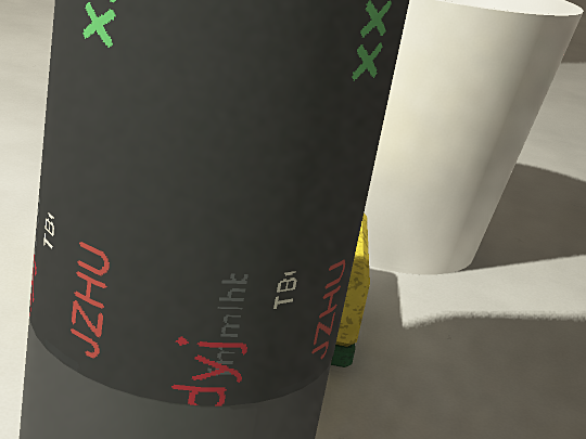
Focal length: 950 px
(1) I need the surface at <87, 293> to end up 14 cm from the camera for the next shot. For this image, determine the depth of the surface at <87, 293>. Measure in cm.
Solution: 15.8
